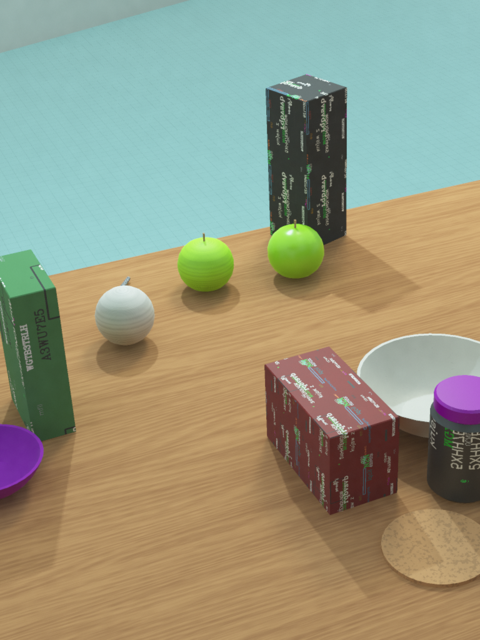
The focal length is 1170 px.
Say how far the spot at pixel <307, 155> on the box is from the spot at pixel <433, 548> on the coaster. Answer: 56.7 cm
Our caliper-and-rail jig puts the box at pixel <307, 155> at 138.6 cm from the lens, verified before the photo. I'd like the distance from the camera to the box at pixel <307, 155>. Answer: 138.6 cm
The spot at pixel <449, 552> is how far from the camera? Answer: 97.2 cm
